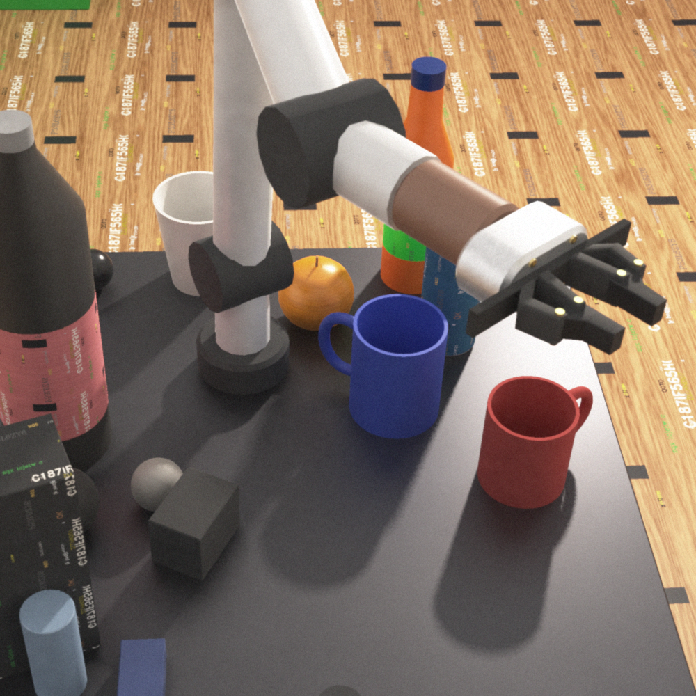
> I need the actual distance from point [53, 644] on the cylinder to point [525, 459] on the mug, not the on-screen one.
about 386 millimetres
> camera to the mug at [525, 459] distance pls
about 1038 millimetres
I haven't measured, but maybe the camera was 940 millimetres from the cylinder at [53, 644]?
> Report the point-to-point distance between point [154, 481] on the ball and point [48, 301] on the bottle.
about 168 millimetres
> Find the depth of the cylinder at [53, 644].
about 879 millimetres
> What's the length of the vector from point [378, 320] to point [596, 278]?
about 450 millimetres
